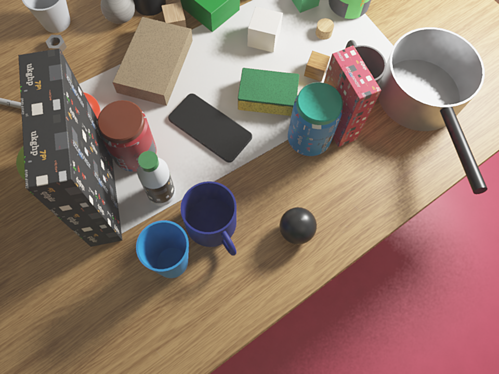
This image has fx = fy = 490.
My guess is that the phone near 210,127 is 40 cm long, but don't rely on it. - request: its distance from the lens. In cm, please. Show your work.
True span ≈ 15.5 cm
Edges: (178, 104), (242, 149)
Apparent span = sqrt((242 - 178)^2 + (149 - 104)^2) = 78 px
Distance from the camera = focal length * true span / apparent span = 490 * 15.5 / 78 = 97.4 cm
